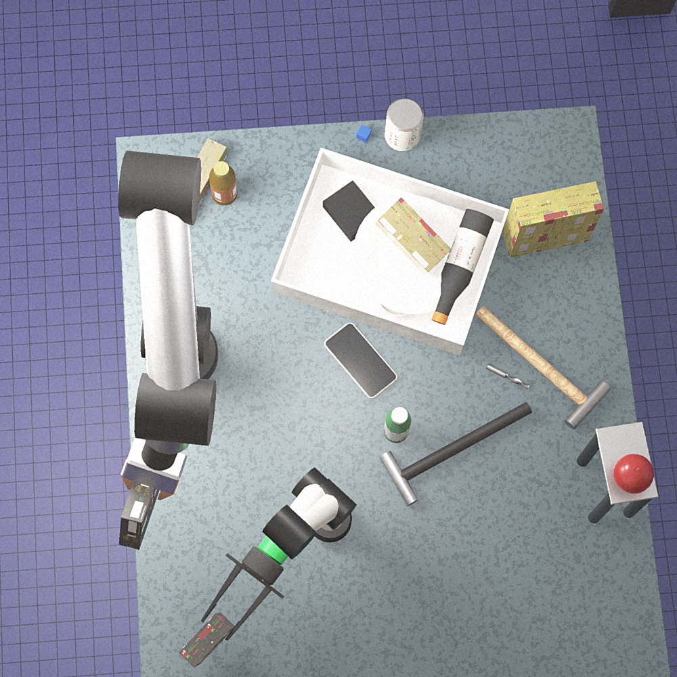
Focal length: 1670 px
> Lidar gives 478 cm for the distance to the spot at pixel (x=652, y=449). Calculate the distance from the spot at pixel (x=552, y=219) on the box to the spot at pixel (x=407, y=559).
83 cm
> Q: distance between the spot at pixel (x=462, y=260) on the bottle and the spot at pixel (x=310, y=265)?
37 cm
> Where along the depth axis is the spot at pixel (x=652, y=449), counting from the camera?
478 cm
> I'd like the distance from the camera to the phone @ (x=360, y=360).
385 cm
